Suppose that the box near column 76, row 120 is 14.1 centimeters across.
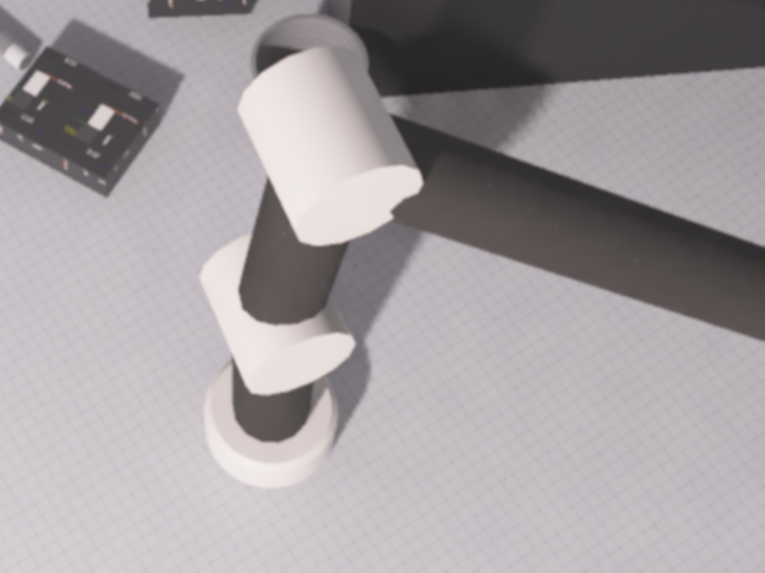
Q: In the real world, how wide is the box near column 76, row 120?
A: 14.1 centimeters
